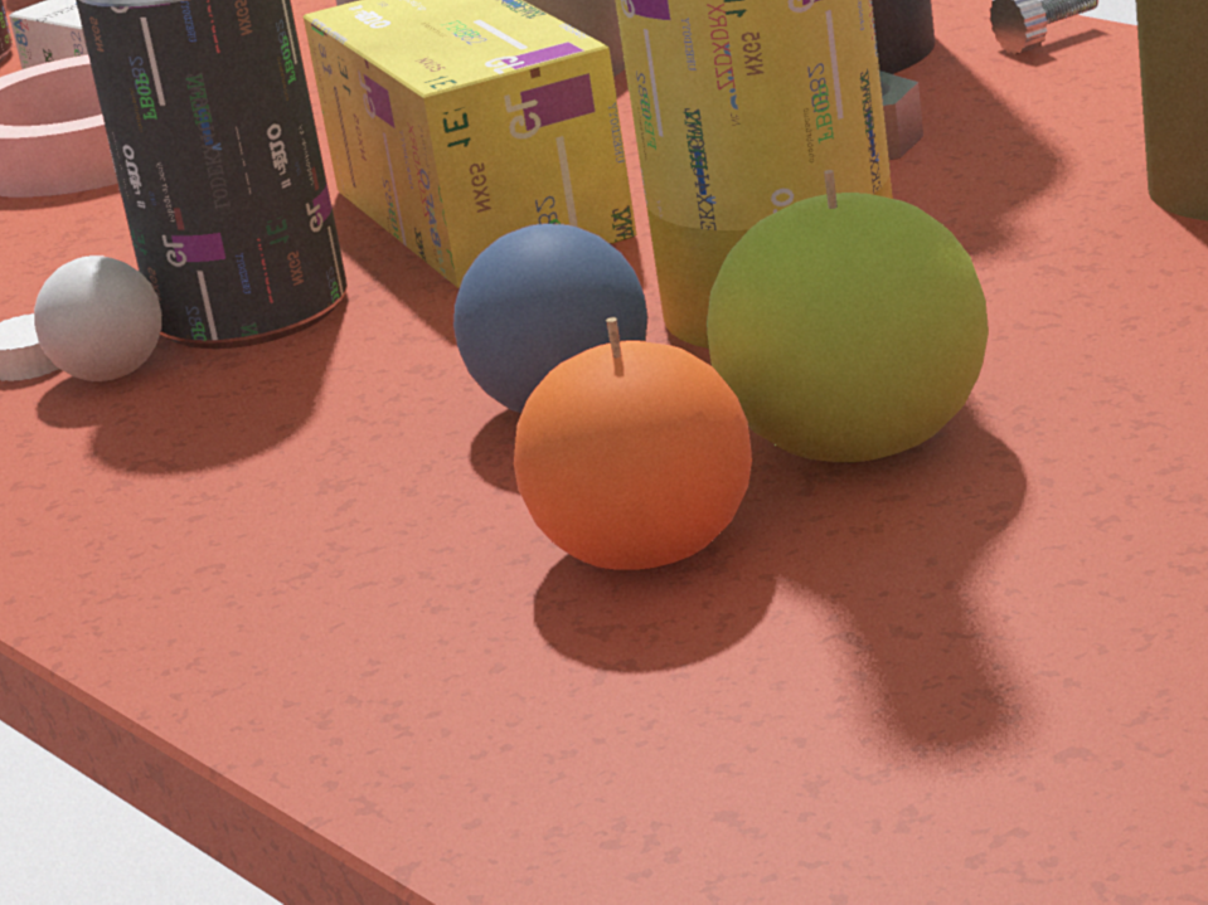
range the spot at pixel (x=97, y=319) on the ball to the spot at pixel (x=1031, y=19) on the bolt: 384 millimetres
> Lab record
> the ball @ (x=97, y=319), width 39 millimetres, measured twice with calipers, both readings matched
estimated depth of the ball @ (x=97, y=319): 889 millimetres
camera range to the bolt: 1077 millimetres
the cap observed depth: 920 millimetres
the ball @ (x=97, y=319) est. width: 39 millimetres
